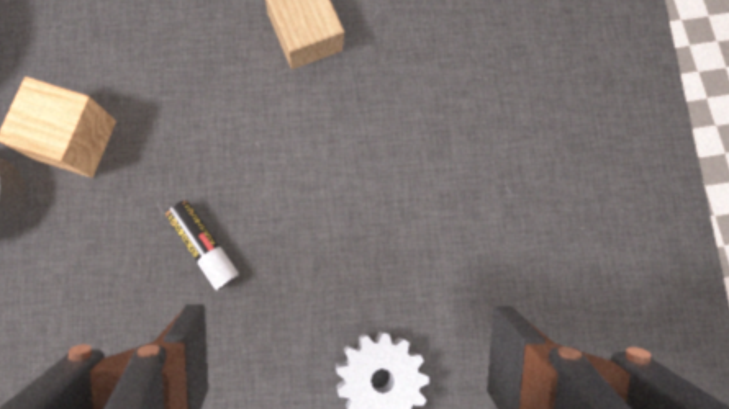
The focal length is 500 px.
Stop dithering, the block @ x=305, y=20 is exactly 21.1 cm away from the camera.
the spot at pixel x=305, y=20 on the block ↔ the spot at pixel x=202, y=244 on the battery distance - 10.5 cm
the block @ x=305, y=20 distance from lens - 21.1 cm
